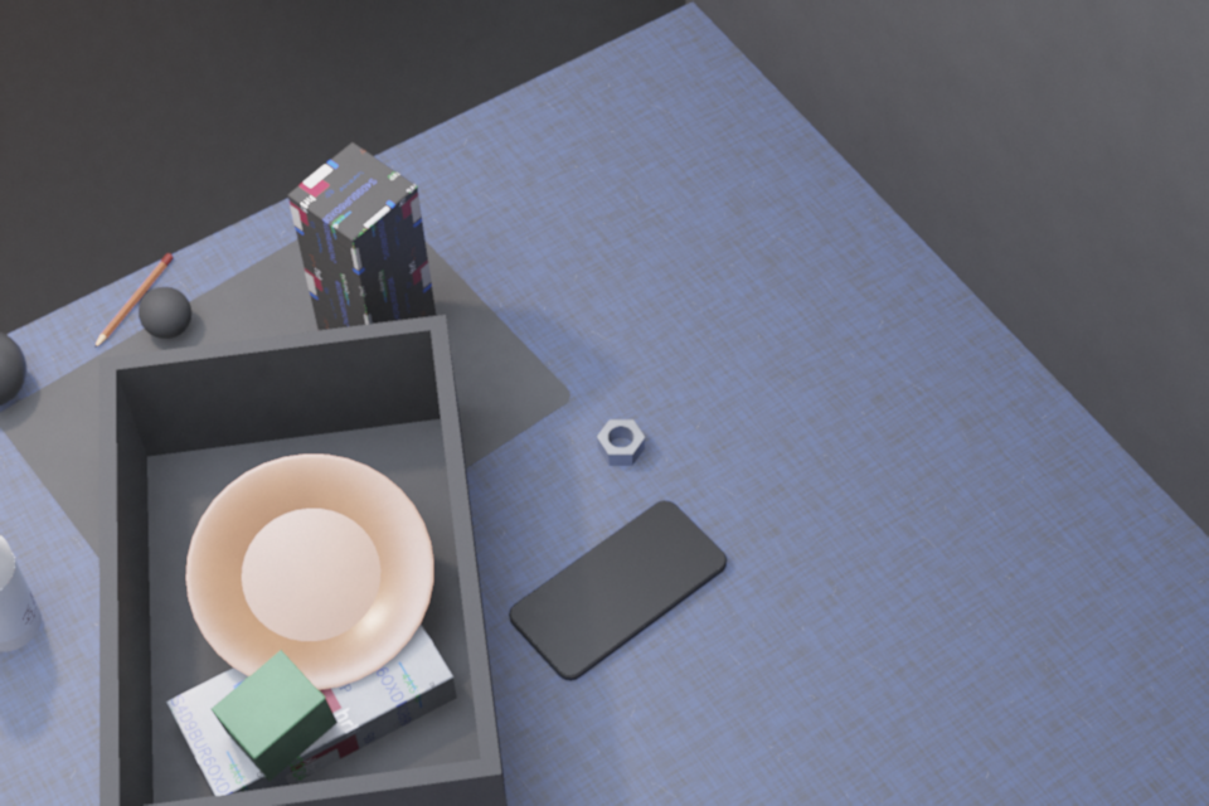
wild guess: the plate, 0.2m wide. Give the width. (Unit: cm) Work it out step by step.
Distance from the camera: about 153.0 cm
Endpoints: (191, 546), (429, 593)
Size in the image = sqrt((429 - 191)^2 + (593 - 546)^2) = 243 px
Focal length: about 2110 px
True size = distance from the camera * size in the image / focal length = 153.0 * 243 / 2110 = 17.6 cm
